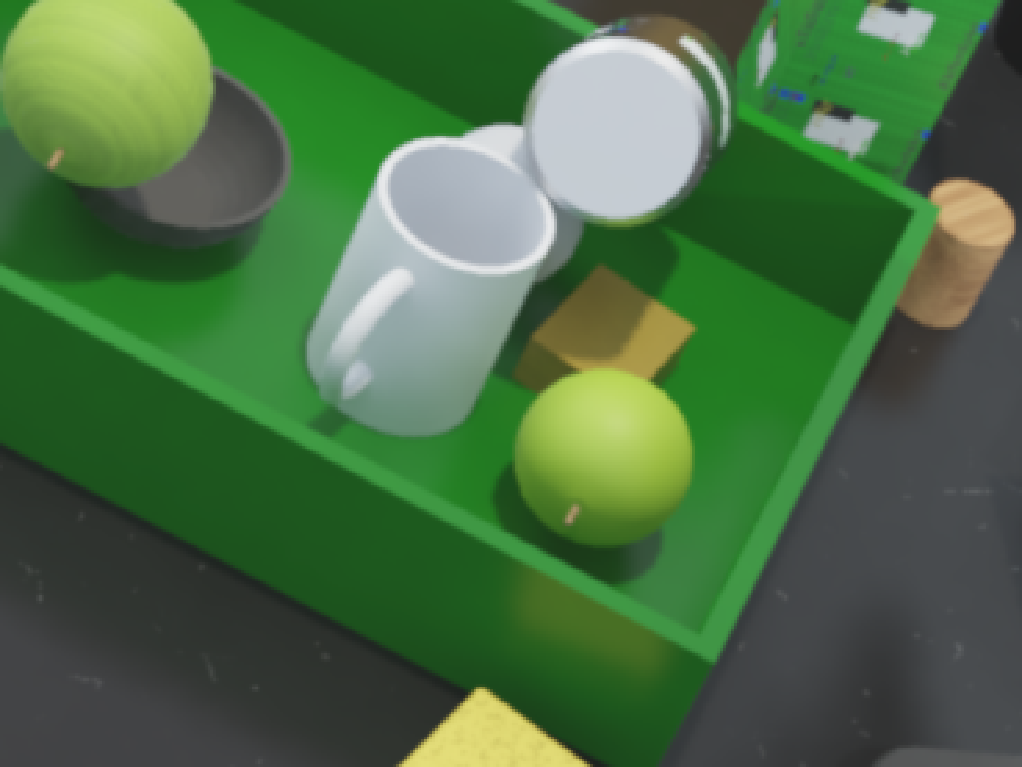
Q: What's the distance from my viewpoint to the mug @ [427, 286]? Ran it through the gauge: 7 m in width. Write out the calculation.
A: 7 m can't be right, so I'll go by the picture.
Actual size ≈ 6.9 cm
Edge pixels: (348, 252), (510, 324)
Size in the image = √((510 − 348)² + (324 − 252)²) = 177 px
Focal length ≈ 5200 px
Depth = focal length × actual size ÷ size in the image = 5200 × 6.9 ÷ 177 = 202.7 cm
